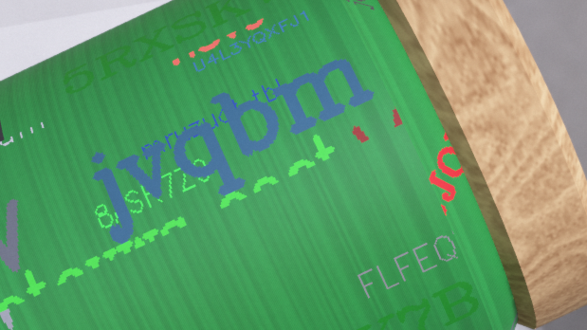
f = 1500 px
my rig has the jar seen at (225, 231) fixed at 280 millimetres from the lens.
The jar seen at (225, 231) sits 280 millimetres from the camera.
